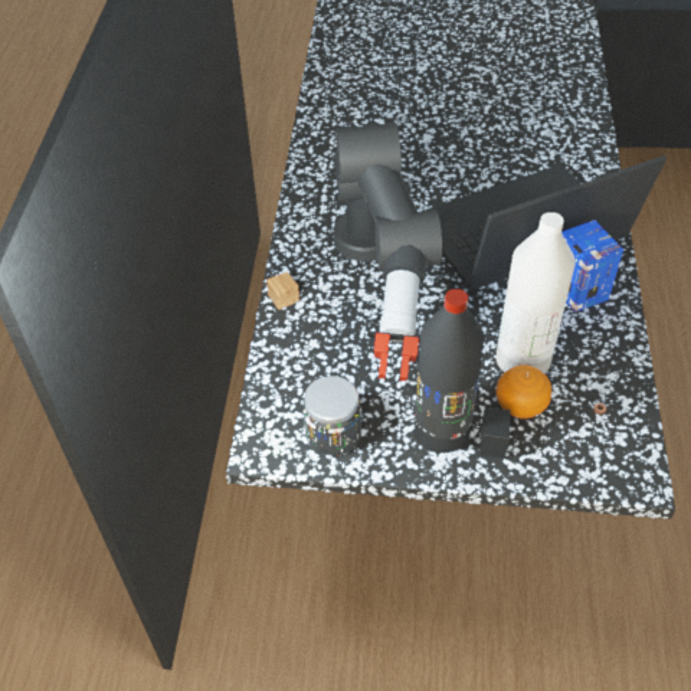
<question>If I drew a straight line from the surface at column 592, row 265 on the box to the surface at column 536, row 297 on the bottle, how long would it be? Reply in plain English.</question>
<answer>The straight-line distance between the surface at column 592, row 265 on the box and the surface at column 536, row 297 on the bottle is 0.21 m.</answer>
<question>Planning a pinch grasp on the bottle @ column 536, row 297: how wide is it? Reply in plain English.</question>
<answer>The bottle @ column 536, row 297 has a width of 0.08 m.</answer>
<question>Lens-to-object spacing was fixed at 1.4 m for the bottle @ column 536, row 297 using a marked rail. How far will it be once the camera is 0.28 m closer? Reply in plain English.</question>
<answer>Going by the figure you gave, it's 1.12 m.</answer>
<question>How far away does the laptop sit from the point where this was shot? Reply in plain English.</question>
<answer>The distance from the camera to the laptop is 1.55 m.</answer>
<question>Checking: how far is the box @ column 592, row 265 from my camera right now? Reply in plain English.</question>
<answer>The camera depth at the box @ column 592, row 265 is 1.55 m.</answer>
